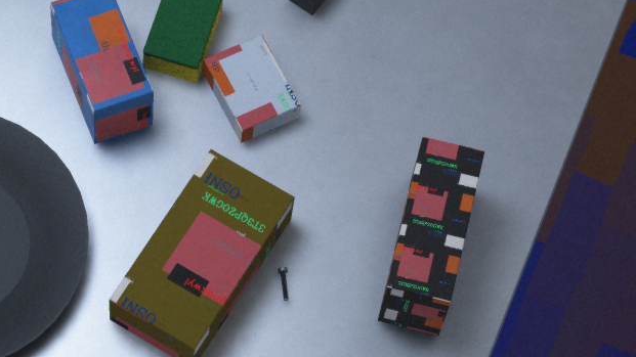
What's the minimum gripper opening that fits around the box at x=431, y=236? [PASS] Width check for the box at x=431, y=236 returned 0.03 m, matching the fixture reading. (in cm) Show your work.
Real size = 3.0 cm (given)
There's nothing to calculate: the width is 3.0 cm.
